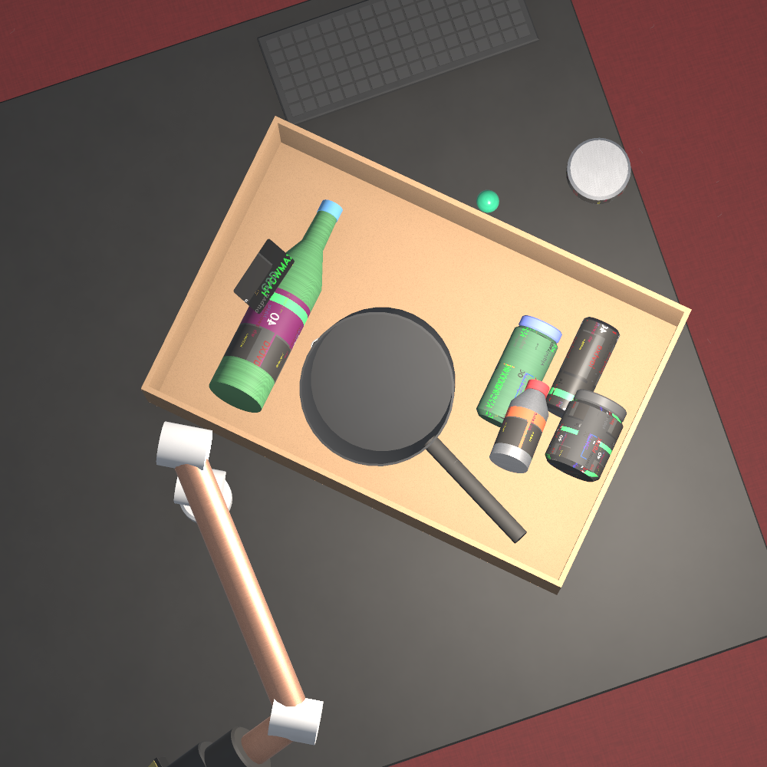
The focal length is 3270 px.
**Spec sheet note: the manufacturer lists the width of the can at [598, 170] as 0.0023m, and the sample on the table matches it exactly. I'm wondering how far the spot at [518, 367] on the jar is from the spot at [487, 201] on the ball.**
Straight line: 0.23m.

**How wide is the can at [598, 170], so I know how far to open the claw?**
About 0.09m, going by the photo. Is 0.0023m a typo?

